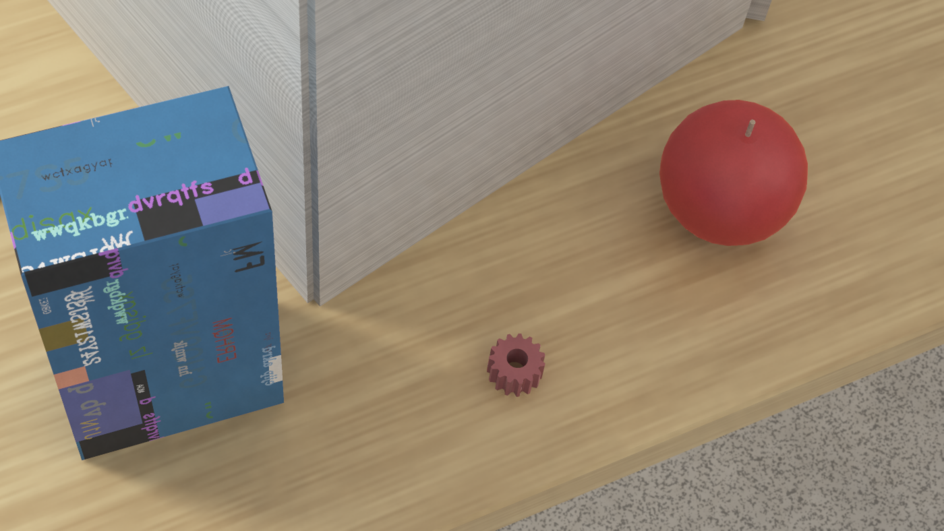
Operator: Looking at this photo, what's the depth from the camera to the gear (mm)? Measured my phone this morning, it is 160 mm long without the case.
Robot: Around 754 mm.
